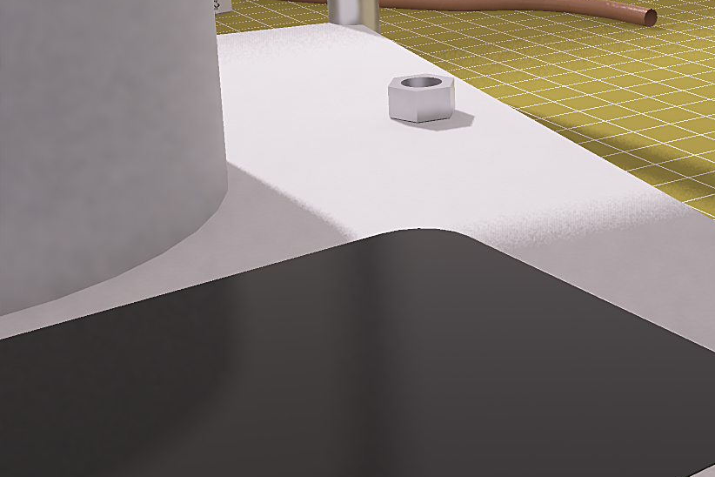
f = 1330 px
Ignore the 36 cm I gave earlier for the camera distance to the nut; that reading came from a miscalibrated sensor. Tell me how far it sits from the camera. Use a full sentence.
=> The depth of the nut is 26.8 cm.
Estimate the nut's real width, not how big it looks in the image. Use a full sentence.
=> In reality, the nut is 1.4 cm wide.
